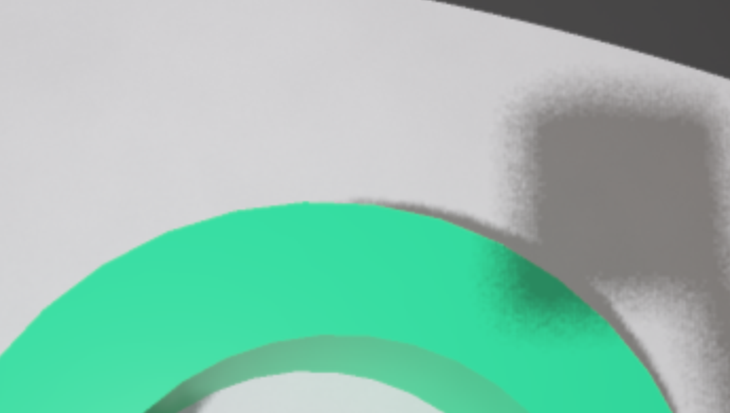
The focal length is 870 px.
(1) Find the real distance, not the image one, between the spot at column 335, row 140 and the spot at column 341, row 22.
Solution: around 2.6 cm
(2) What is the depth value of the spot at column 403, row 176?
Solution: around 15.6 cm
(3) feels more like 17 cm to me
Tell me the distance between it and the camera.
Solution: around 15.6 cm
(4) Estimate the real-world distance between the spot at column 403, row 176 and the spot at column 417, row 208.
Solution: around 0.6 cm
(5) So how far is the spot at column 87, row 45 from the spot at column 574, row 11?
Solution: around 10.1 cm
